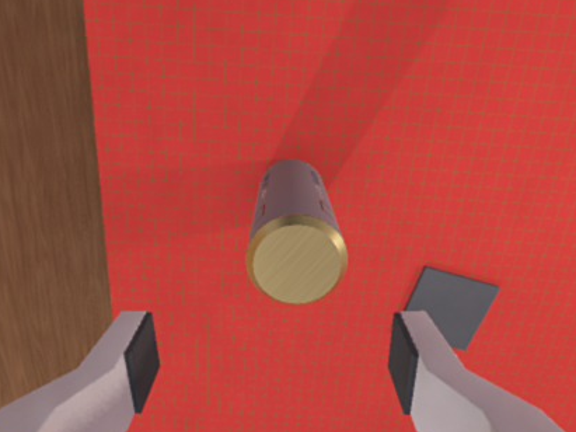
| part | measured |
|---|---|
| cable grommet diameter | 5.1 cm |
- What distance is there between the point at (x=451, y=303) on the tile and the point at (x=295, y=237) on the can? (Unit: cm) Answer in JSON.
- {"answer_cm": 23.3}
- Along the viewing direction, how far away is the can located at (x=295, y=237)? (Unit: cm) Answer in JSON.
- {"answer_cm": 19.2}
